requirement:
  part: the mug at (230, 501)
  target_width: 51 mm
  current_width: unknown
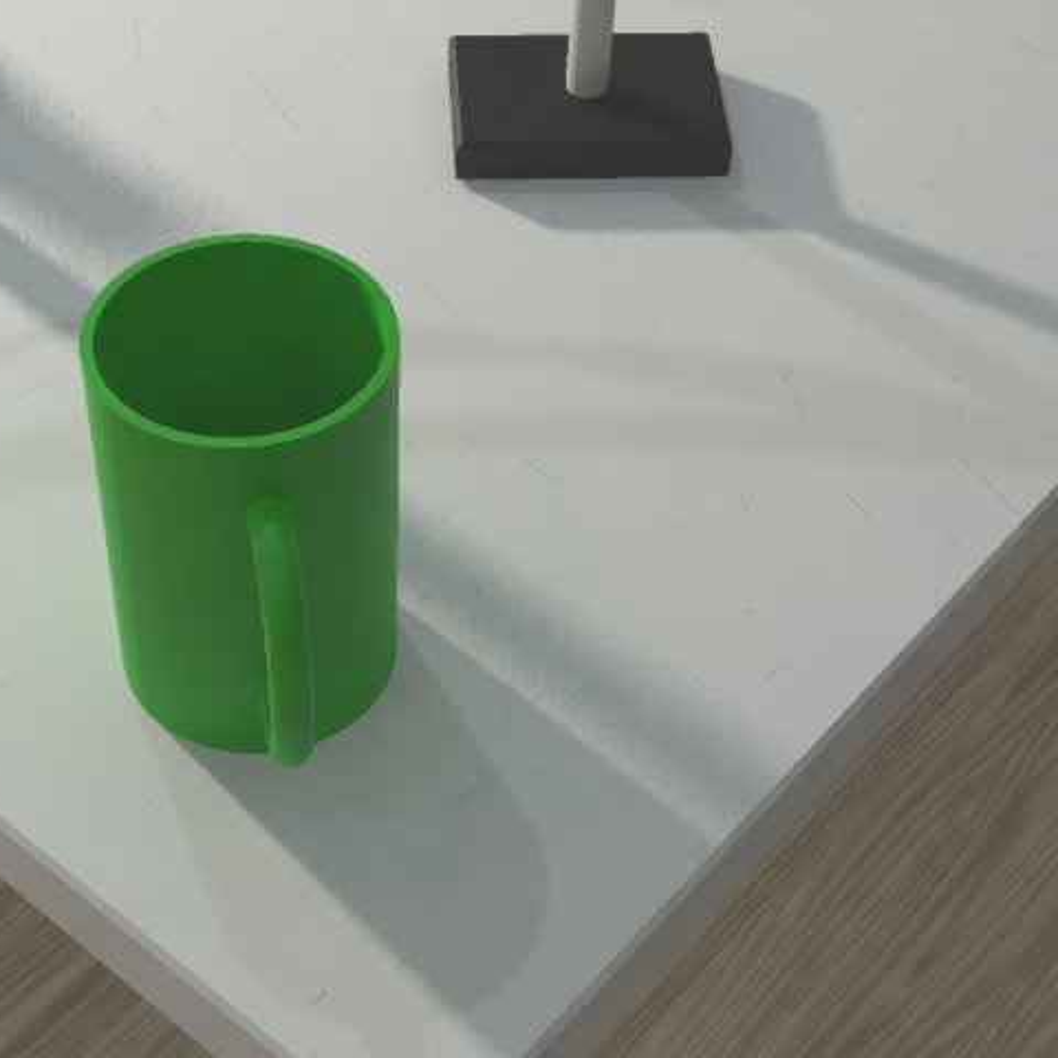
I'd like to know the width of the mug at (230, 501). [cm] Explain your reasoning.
Depth ≈ 49.9 cm
Edges: (100, 500), (397, 500)
Span in the image = 397 − 100 = 297 px
Focal length ≈ 2130 px
Physical span = depth × span in the image ÷ focal length = 49.9 × 297 ÷ 2130 = 7.0 cm
